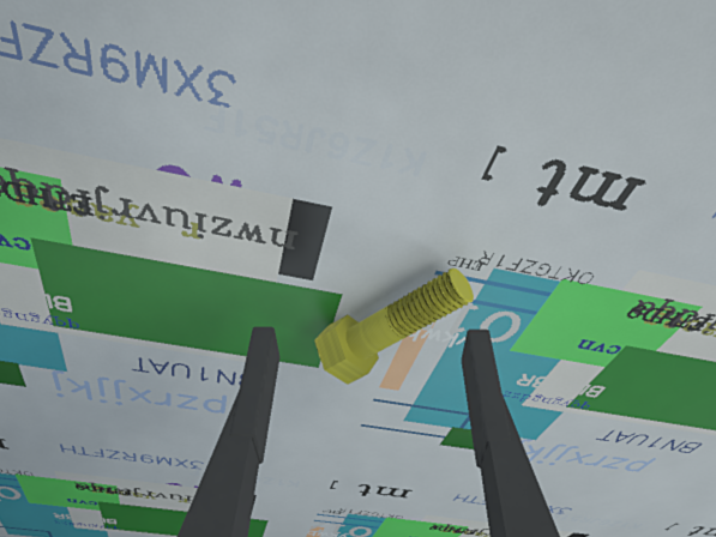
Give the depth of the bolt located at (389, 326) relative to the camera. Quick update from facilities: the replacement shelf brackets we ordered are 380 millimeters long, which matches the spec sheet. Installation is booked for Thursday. Approximately 160 millimeters.
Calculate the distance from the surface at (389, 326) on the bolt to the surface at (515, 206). Approximately 51 millimeters.
